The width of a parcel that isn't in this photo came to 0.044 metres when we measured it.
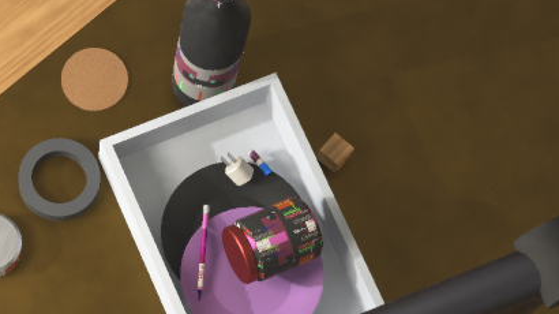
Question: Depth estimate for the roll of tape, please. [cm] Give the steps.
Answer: True span: about 11.0 cm
Endpoints: (19, 179), (100, 179)
Span in pixels = 100 - 19 = 81 px
Focal length: about 1820 px
Depth = focal length * true span / span in pixels = 1820 * 11.0 / 81 = 247.2 cm
